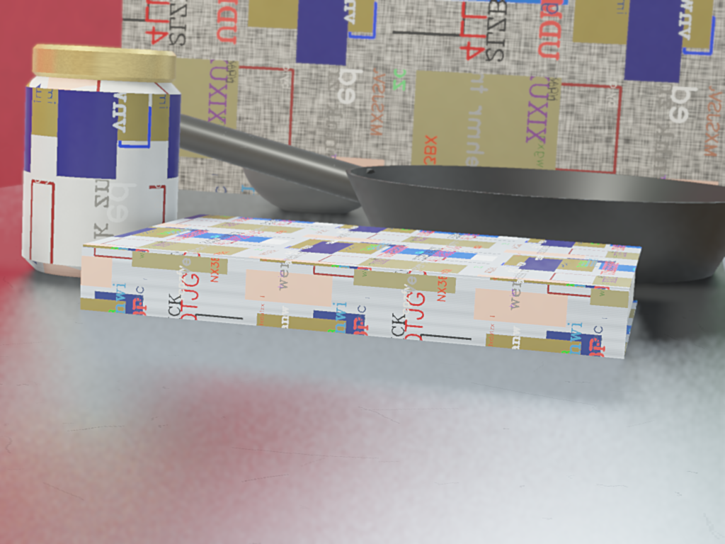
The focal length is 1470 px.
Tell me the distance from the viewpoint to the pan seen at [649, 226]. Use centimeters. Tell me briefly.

Its depth is about 75.1 centimeters.

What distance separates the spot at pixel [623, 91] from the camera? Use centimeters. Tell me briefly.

Its depth is about 128.3 centimeters.

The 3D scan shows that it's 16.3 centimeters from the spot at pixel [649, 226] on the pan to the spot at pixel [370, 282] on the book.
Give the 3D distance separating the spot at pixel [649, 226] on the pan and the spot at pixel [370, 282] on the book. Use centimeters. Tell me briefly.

16.3 centimeters, as you mentioned.

